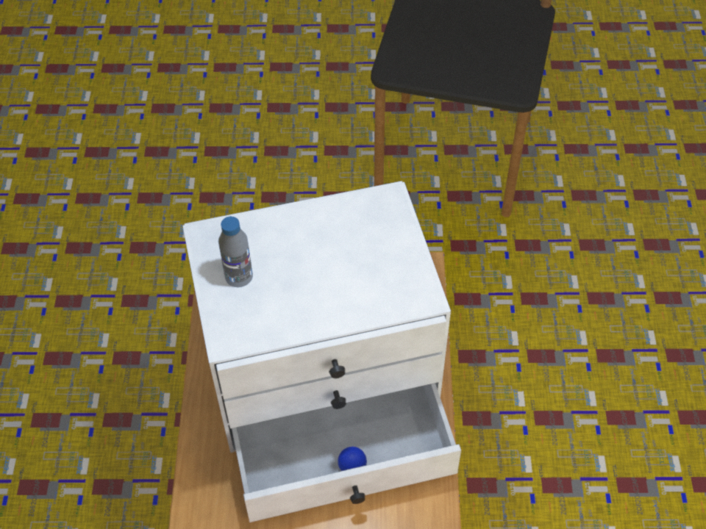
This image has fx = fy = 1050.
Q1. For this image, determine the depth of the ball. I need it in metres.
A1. 1.87

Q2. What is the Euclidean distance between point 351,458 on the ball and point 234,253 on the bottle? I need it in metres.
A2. 0.45

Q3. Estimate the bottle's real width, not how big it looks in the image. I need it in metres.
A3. 0.04

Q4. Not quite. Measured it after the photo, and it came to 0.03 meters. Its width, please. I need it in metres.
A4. 0.03

